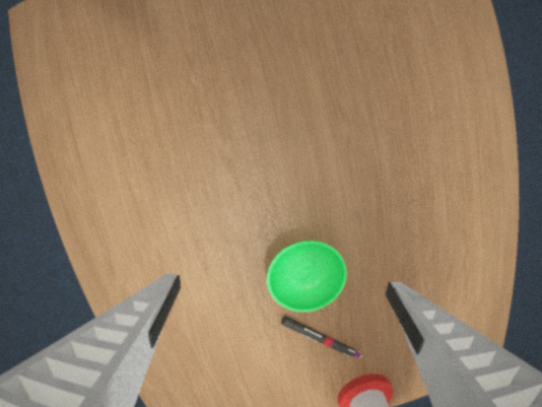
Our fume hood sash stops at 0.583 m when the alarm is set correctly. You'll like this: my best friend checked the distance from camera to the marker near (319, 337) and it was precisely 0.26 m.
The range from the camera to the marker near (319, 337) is 0.26 m.
